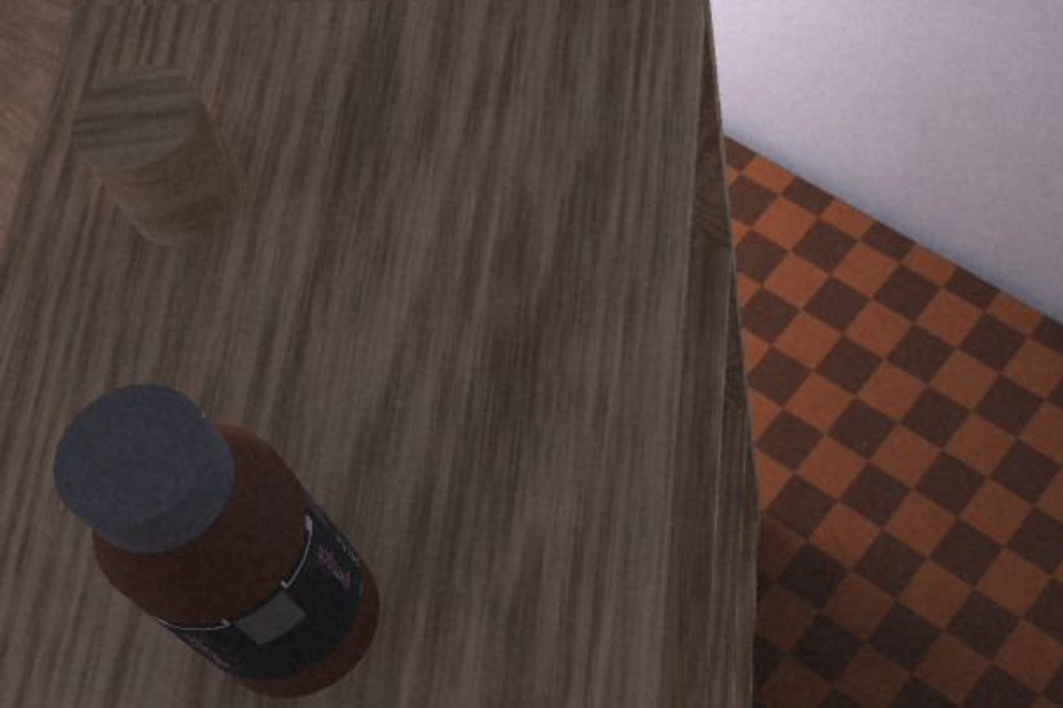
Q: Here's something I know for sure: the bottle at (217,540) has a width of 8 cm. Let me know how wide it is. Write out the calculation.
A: Physical size ≈ 8.0 cm (given)
There's nothing to calculate: the width is 8.0 cm.
